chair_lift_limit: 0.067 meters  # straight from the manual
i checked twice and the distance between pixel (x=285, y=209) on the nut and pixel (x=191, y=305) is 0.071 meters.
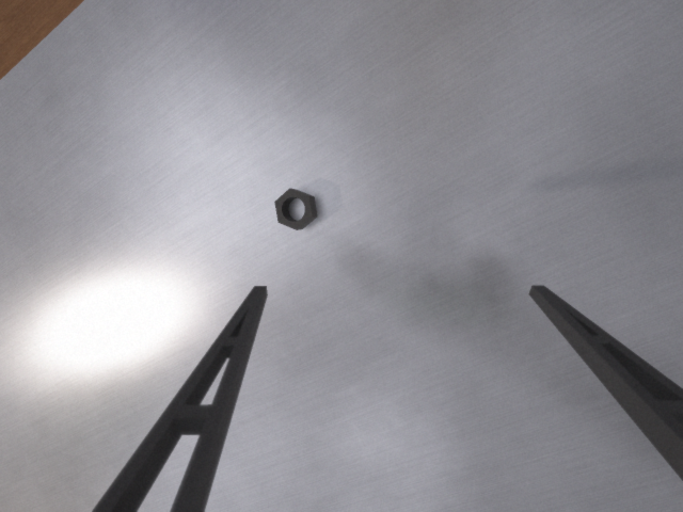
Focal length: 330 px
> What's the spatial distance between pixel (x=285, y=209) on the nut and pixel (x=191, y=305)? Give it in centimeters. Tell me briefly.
I'll go with the given 7.1 centimetres.
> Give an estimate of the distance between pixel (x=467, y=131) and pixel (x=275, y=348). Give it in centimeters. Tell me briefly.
I get 12.7 centimetres.
